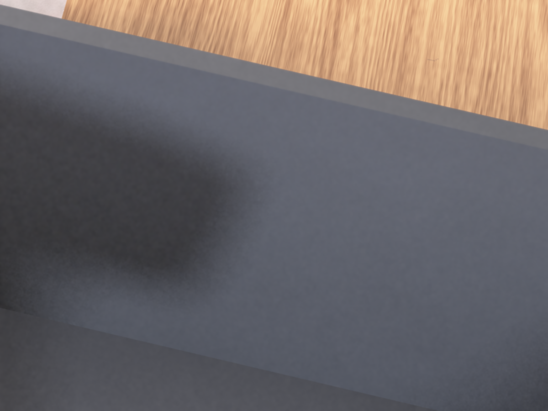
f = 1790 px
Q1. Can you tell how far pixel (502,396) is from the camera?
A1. Around 27.1 inches.

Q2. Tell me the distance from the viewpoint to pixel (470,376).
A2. Around 26.8 inches.

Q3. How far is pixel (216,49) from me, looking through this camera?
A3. Around 31.9 inches.

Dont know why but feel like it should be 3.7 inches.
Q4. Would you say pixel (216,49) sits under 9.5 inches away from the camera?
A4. No.

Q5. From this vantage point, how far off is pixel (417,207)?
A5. Around 24 inches.

